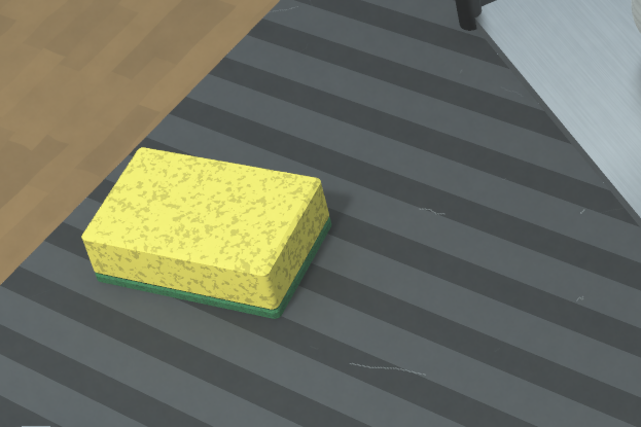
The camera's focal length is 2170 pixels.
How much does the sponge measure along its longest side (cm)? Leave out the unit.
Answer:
11.2
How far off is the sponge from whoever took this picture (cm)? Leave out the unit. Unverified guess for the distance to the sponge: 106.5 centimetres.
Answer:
106.7
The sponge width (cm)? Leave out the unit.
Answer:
7.3
